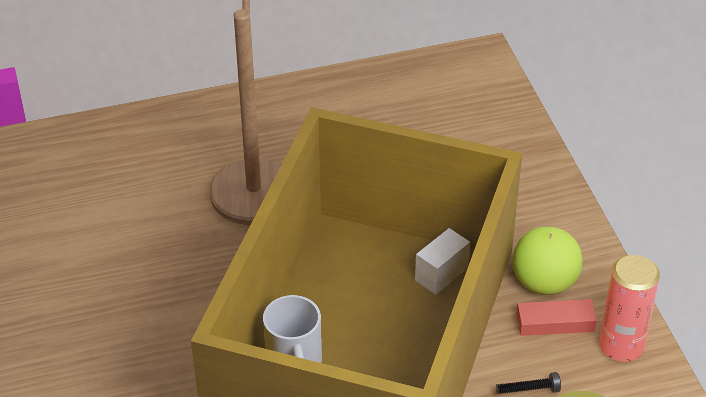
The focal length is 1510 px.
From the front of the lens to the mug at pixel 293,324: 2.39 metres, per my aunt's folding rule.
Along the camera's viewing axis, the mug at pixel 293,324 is 2.39 metres out.
